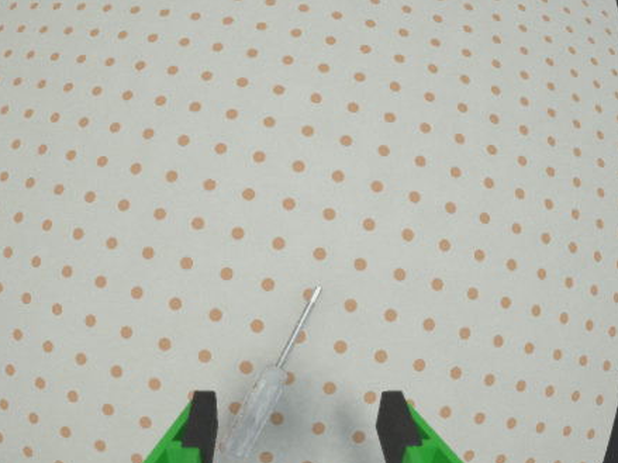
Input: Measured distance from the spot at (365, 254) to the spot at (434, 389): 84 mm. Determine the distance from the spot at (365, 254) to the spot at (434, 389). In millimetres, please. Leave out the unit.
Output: 84
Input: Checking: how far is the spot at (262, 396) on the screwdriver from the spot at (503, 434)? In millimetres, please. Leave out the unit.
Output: 144
